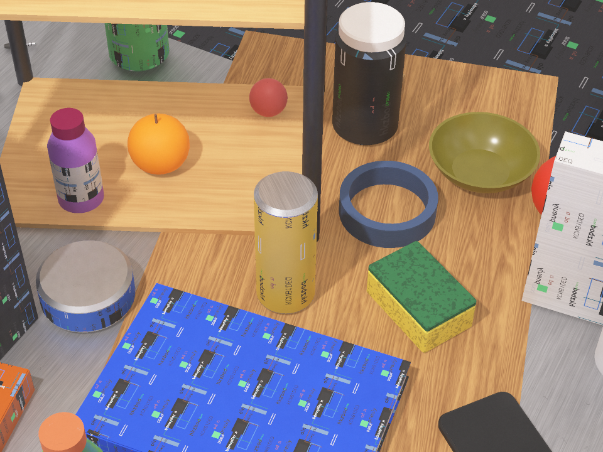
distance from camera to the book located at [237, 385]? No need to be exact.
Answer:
97 cm.
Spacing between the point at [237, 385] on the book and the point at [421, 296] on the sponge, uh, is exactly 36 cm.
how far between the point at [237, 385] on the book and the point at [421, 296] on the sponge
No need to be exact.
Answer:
36 cm.
